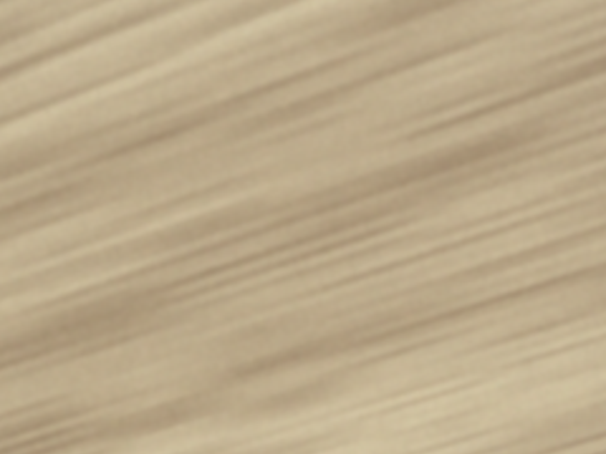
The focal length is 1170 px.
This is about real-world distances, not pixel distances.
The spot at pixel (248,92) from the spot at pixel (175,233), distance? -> 3.4 cm
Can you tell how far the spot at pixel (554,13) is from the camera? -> 21.2 cm
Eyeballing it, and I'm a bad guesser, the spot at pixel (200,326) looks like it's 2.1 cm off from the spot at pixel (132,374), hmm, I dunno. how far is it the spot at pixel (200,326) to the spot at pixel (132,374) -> 2 cm
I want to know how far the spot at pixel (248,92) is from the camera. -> 22.2 cm
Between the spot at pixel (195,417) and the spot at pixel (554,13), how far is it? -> 11.7 cm
